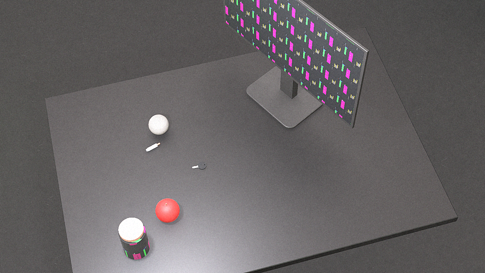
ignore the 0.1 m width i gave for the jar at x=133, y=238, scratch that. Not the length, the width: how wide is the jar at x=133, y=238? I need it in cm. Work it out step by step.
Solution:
Depth ≈ 205.2 cm
Opposite edges: (121, 242), (146, 234)
Span in pixels = √((146 − 121)² + (242 − 234)²) = 26 px
Focal length ≈ 740 px
Real span = depth × span in pixels ÷ focal length = 205.2 × 26 ÷ 740 = 7.2 cm
